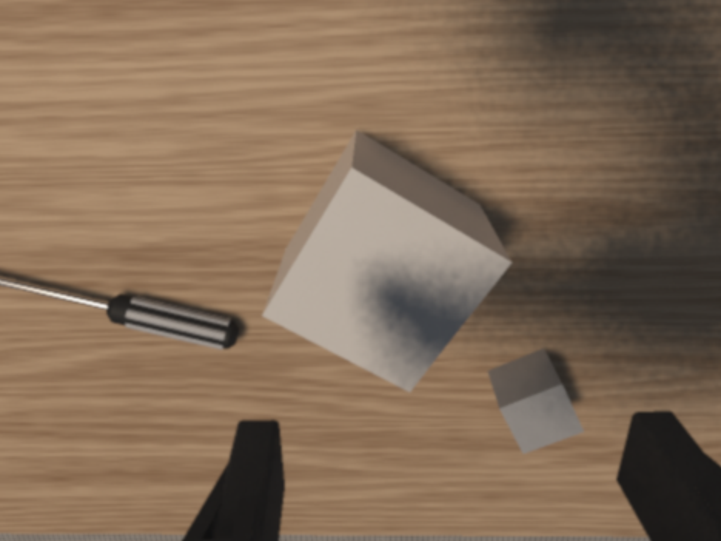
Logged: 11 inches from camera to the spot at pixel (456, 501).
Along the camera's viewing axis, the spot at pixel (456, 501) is 11 inches out.
